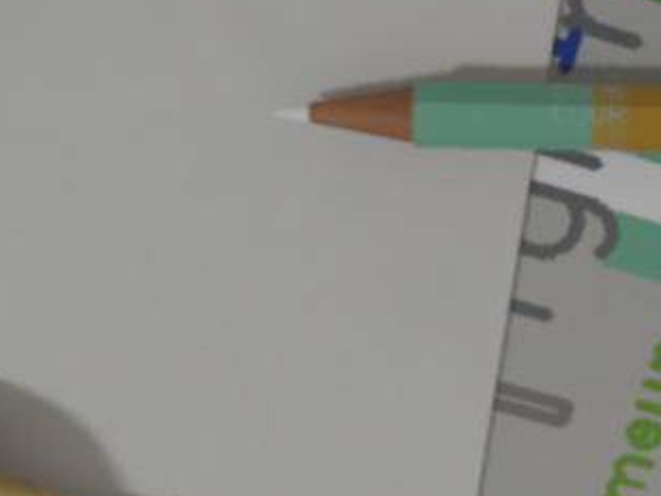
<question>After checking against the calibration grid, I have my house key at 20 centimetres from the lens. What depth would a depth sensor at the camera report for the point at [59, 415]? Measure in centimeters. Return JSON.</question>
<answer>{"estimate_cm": 22}</answer>
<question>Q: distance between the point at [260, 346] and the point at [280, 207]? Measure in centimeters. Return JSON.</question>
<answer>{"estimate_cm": 2}</answer>
